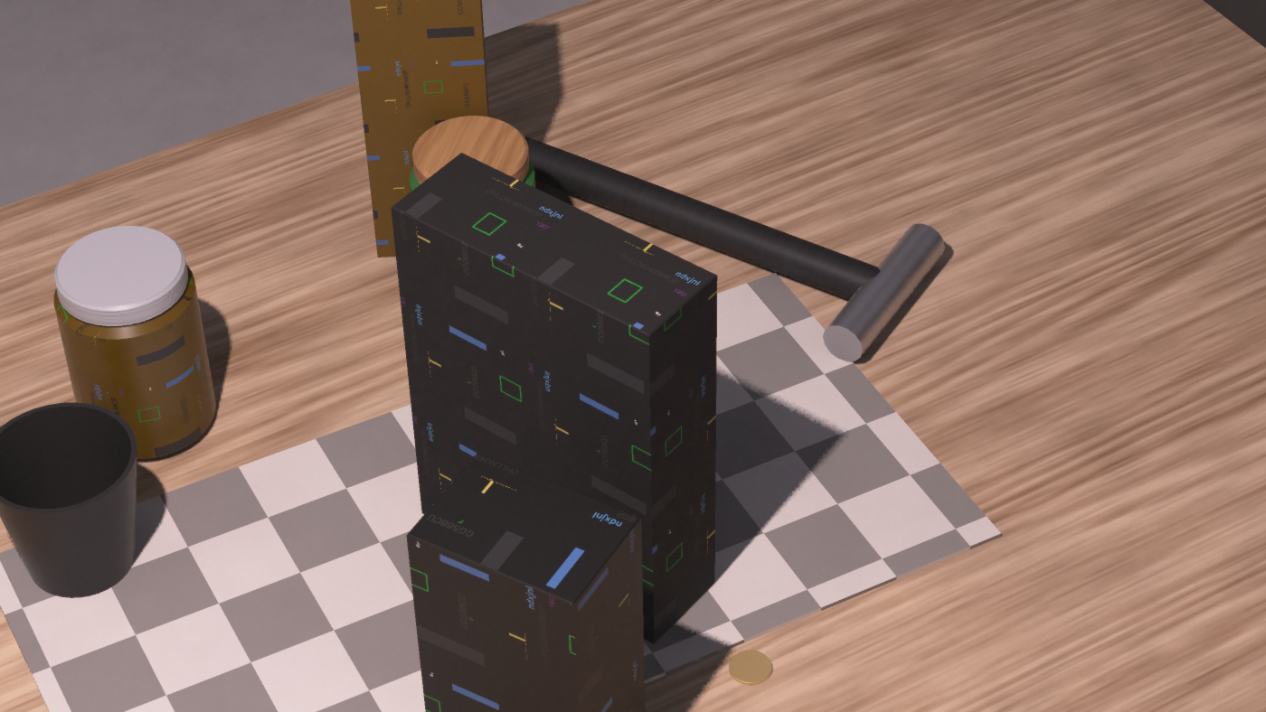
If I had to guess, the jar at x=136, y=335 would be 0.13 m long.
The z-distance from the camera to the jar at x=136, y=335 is 1.47 m.
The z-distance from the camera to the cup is 1.47 m.
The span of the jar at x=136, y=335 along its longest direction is 0.14 m.
